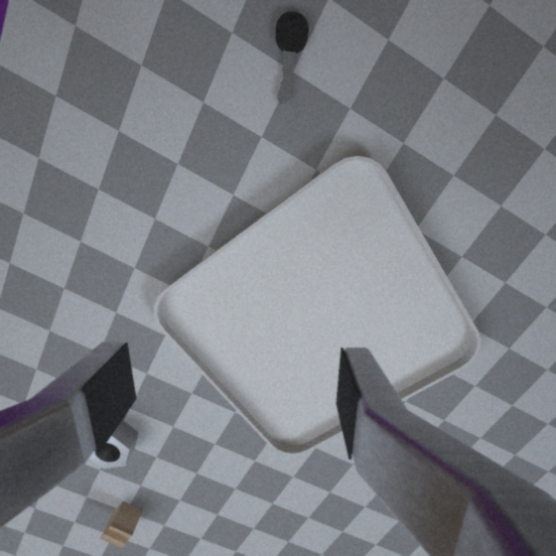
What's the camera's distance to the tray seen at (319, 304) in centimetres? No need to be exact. about 21 centimeters
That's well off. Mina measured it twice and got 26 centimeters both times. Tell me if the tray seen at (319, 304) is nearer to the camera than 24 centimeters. no
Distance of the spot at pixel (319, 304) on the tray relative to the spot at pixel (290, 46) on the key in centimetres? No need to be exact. about 19 centimeters
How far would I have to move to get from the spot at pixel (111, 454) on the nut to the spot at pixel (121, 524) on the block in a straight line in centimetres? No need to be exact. about 9 centimeters
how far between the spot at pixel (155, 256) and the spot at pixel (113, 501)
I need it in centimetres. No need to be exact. about 30 centimeters
